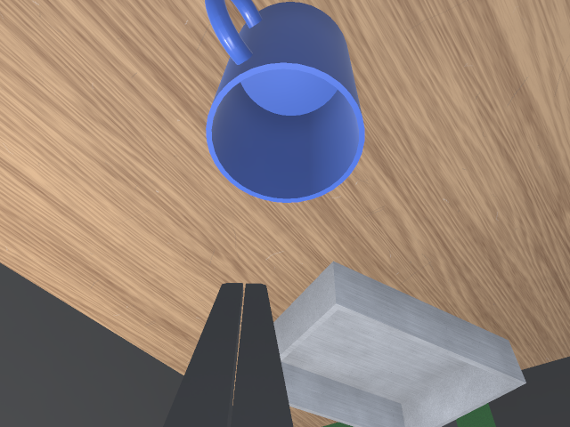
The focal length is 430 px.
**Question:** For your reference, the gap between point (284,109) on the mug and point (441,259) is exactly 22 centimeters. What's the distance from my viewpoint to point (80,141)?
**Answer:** 34.9 centimeters.

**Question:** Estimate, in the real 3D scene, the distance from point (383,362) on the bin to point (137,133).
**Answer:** 39.7 centimeters.

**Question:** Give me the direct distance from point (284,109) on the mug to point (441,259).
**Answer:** 22 centimeters.

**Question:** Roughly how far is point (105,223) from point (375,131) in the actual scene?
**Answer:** 26.2 centimeters.

